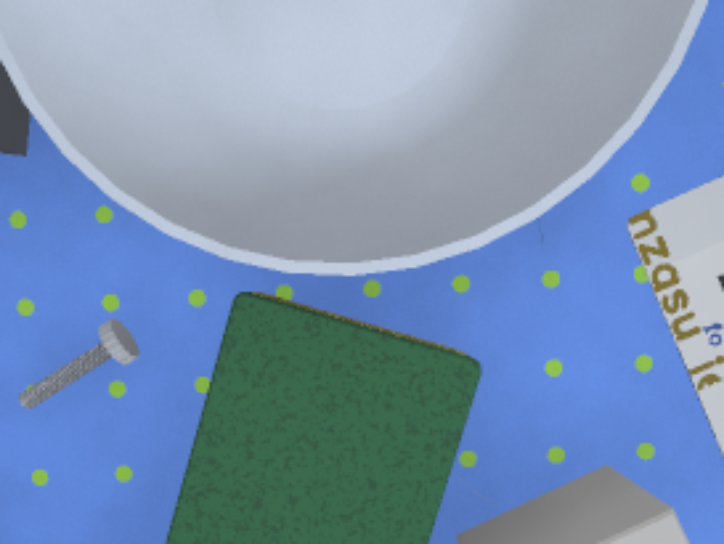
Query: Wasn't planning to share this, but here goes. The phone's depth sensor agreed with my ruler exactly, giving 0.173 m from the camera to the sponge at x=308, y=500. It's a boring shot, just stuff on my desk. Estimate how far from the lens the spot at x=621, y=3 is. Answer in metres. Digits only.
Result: 0.182
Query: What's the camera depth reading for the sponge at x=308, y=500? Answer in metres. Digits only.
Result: 0.173
